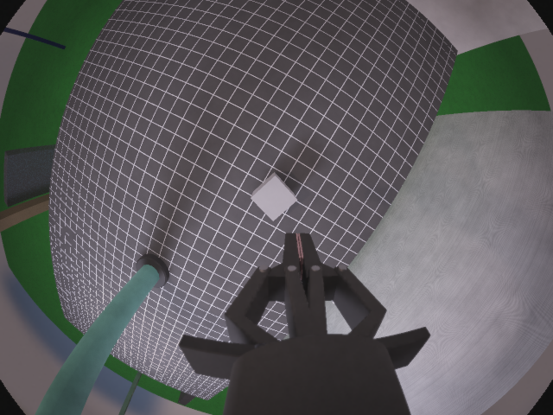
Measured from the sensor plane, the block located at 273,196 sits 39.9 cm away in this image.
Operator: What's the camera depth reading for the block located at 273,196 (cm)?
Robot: 39.9cm
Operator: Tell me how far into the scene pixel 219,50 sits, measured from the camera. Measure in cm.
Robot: 36.4cm
